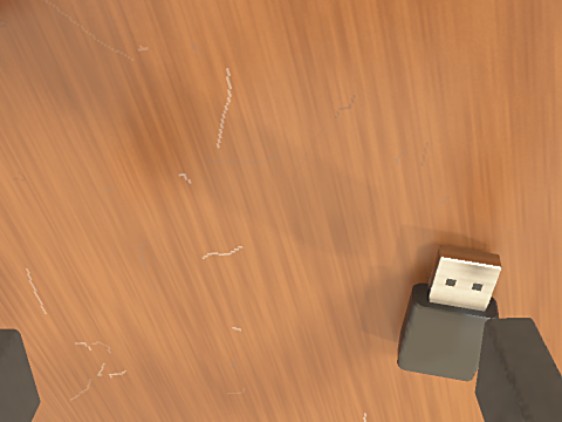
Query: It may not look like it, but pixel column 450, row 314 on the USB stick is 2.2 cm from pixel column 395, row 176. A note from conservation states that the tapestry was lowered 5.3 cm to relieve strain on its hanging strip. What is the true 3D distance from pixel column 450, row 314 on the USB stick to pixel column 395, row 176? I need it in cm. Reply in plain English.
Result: Between pixel column 450, row 314 on the USB stick and pixel column 395, row 176, the distance is 2.2 cm.
